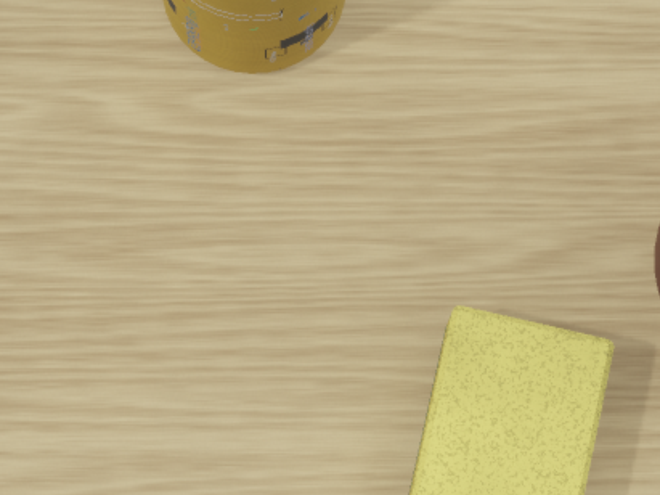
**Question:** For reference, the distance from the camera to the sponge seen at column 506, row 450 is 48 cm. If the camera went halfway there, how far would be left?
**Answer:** Going by the figure you gave, it's 24 cm.

